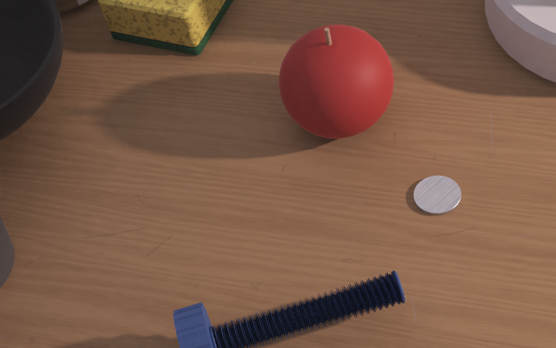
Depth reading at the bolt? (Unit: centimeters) I'd estimate 46.7 cm.
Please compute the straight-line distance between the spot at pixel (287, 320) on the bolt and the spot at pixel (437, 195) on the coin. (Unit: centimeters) Estimated: 10.8 cm.
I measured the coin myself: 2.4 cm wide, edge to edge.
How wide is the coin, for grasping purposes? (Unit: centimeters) 2.4 cm wide.
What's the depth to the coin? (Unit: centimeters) That's 53.3 cm.
